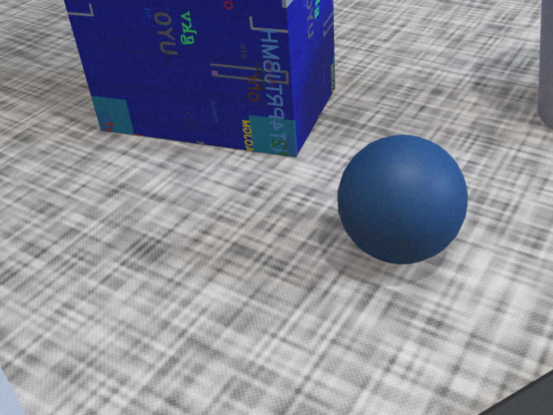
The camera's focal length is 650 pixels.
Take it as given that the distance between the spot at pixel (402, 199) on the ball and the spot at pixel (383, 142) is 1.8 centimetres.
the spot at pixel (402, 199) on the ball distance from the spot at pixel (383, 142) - 1.8 centimetres.
